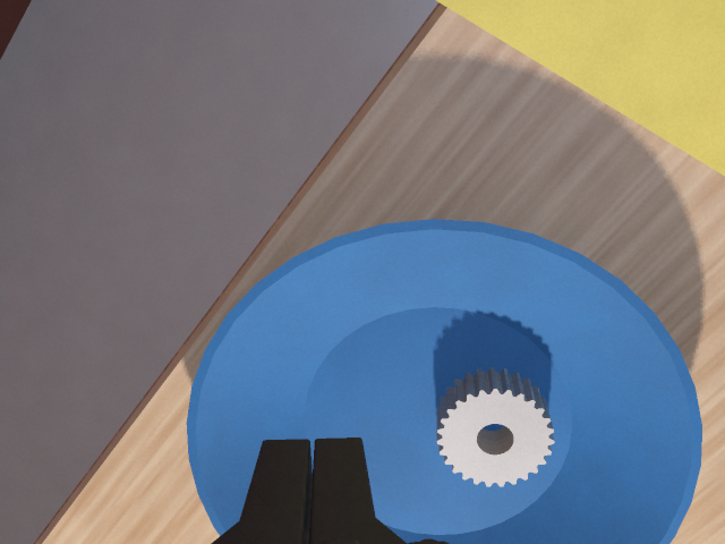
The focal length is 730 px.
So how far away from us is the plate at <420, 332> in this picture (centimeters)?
23.5

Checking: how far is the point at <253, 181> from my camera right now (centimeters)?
89.9

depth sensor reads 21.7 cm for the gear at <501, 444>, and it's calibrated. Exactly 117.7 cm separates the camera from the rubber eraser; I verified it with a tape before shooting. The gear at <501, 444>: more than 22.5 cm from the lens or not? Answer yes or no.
no

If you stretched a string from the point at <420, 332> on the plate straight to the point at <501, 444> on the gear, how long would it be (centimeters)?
4.1

